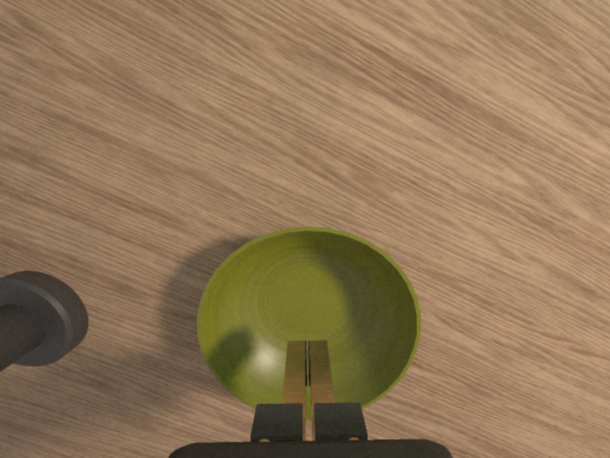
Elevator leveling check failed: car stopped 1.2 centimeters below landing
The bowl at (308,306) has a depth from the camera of 23.5 centimeters.
